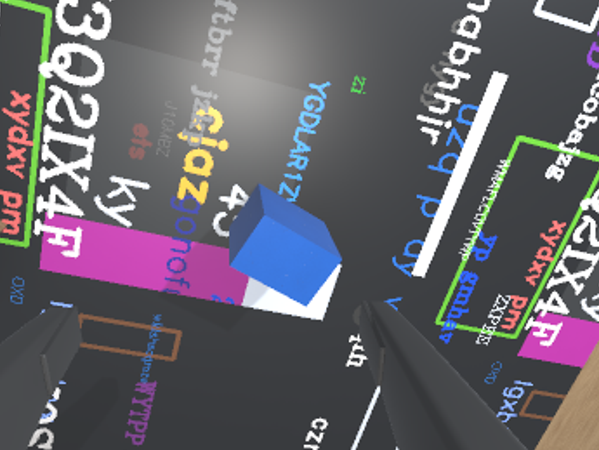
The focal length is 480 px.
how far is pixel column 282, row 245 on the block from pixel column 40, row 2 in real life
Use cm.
14.9 cm
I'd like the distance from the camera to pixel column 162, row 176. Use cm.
23.7 cm
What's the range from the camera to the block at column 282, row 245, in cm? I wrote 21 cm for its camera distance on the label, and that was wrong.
21.2 cm
